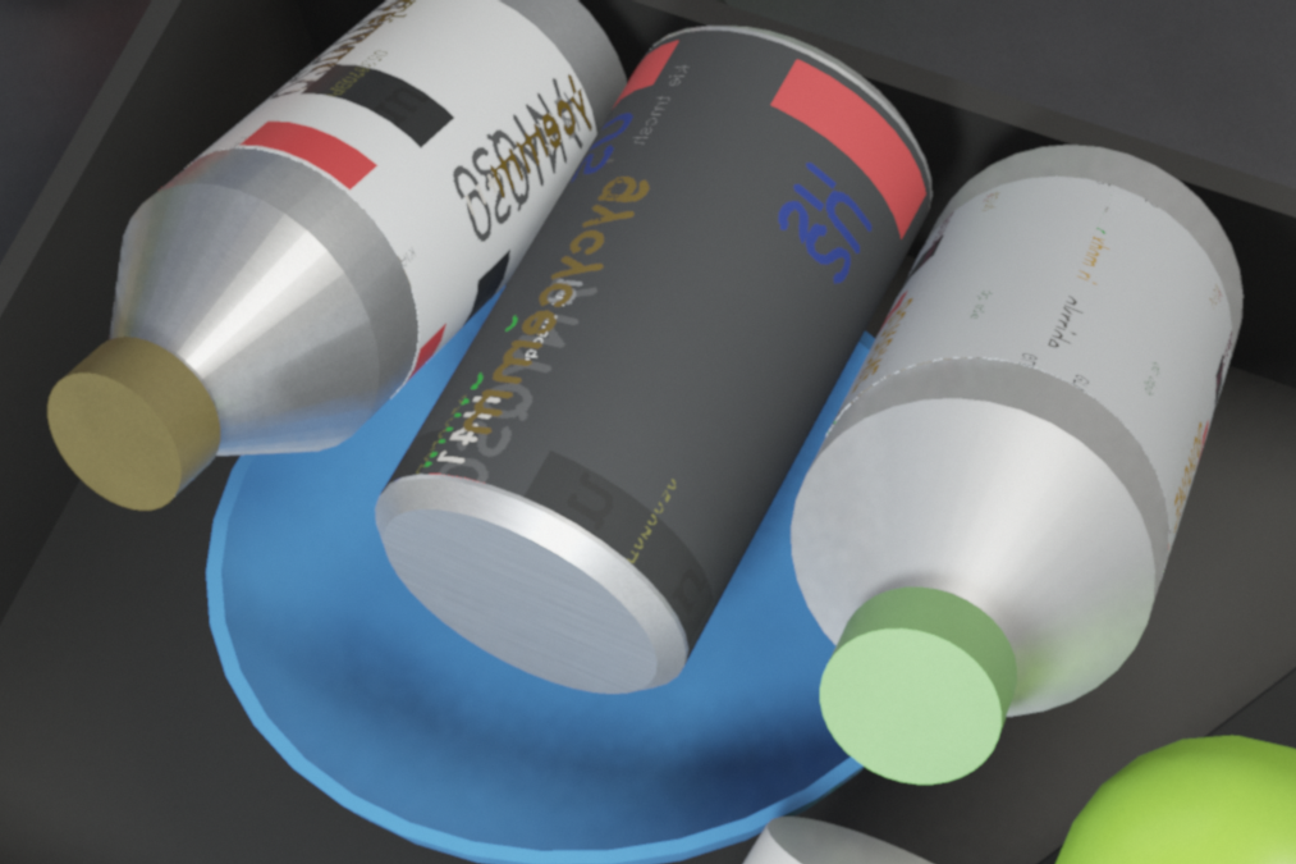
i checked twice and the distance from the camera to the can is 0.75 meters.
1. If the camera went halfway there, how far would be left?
0.375 meters
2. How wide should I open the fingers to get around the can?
0.082 meters
